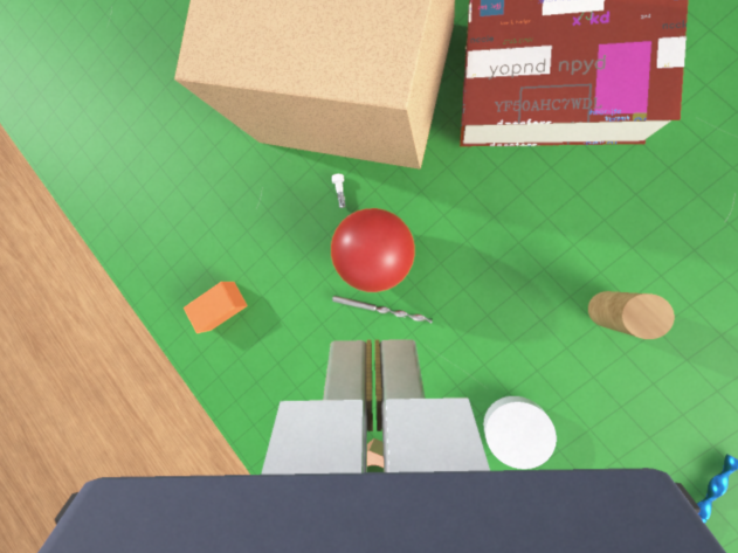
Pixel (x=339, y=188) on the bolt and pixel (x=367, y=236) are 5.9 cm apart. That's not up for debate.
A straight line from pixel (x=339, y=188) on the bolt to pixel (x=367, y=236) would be 5.9 cm long.
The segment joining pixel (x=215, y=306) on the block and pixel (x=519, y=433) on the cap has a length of 19 cm.
